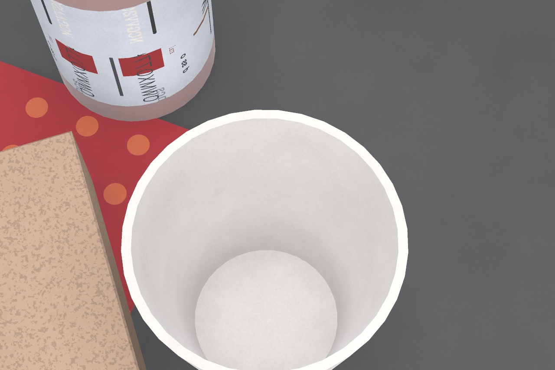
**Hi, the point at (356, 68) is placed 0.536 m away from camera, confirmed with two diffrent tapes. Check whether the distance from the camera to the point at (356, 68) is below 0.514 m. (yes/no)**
no

